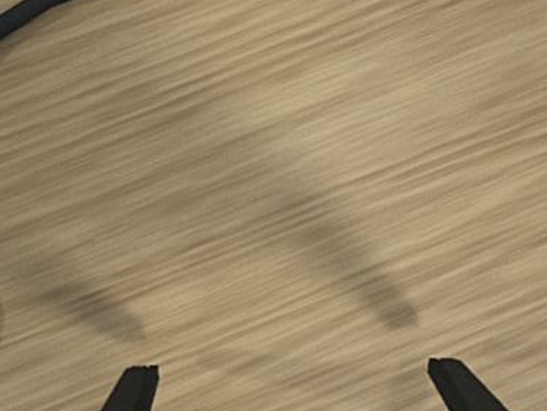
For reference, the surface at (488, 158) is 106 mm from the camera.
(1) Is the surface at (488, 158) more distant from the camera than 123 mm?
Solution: no
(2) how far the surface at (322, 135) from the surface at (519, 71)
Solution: It comes to 46 mm.
